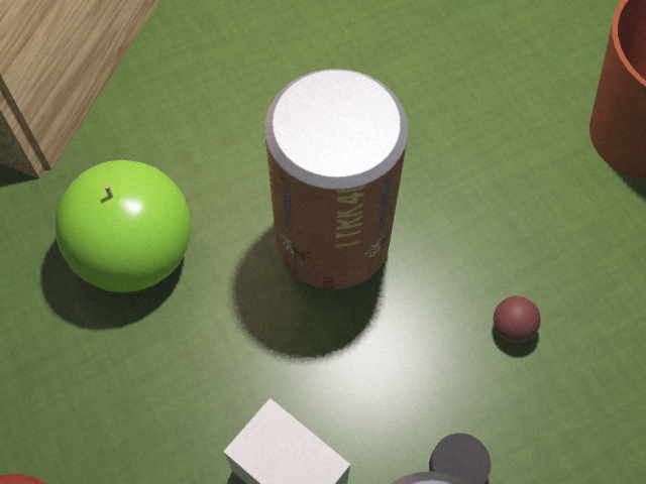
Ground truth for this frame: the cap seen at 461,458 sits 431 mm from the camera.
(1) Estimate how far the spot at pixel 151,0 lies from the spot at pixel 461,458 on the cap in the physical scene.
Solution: 354 mm
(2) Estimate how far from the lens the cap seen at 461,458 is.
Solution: Depth: 431 mm.
